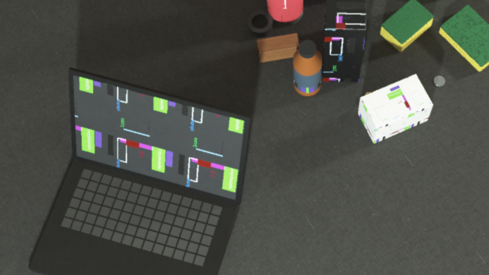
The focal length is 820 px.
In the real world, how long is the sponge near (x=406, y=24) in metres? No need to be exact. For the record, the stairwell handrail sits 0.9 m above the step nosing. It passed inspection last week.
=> Estimated 0.1 m.
